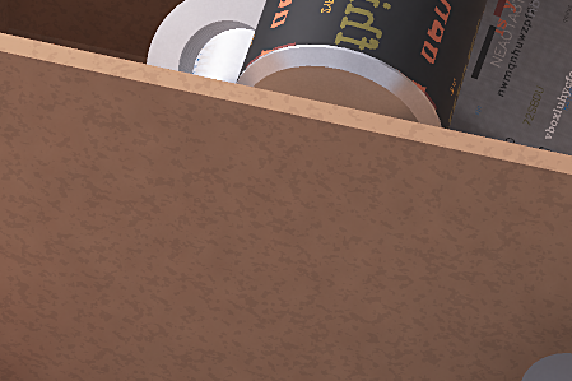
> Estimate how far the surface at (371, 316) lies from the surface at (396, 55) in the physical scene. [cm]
8.8 cm.
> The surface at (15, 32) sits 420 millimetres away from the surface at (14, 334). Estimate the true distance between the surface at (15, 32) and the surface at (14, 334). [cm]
42 cm.
